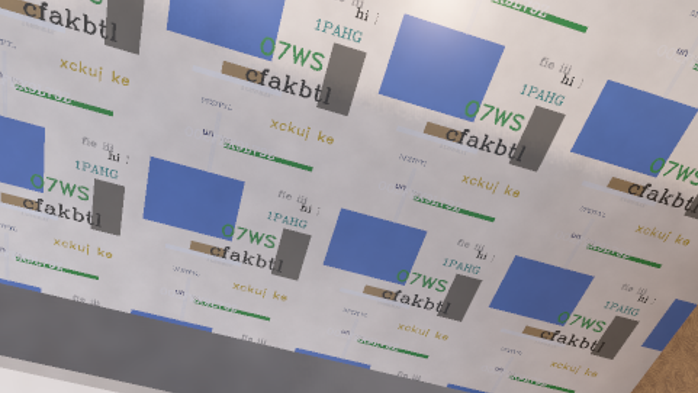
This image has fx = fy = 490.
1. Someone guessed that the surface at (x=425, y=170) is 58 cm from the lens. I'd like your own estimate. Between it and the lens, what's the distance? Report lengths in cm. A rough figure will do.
81 cm.
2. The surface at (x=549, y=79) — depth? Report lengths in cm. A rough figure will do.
74 cm.
